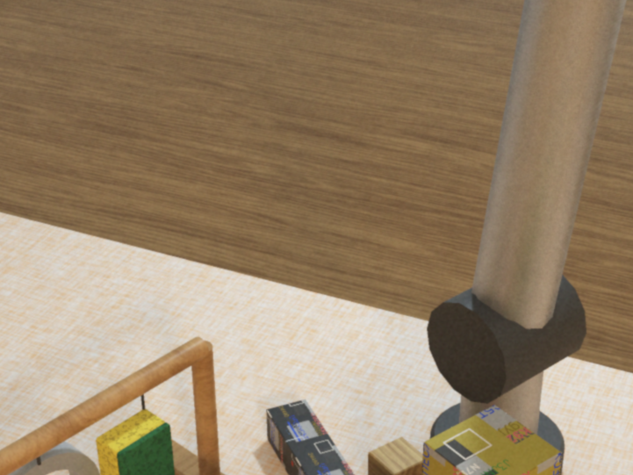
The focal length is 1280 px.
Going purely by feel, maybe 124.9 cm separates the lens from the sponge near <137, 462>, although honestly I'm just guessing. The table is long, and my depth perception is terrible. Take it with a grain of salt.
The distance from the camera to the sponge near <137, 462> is 108.1 cm.
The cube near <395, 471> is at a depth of 118.7 cm.
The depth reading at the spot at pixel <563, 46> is 96 cm.
